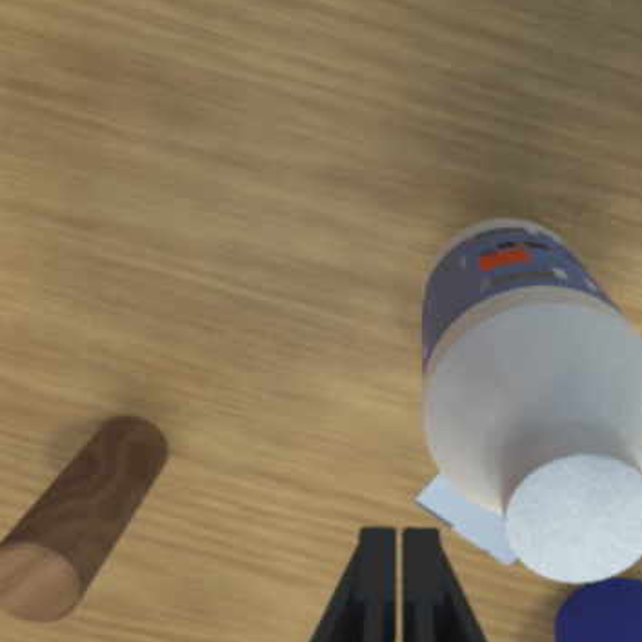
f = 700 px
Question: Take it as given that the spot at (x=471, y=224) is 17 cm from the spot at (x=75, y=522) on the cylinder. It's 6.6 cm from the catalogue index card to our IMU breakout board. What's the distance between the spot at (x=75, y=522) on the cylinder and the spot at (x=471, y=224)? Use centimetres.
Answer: 17 cm

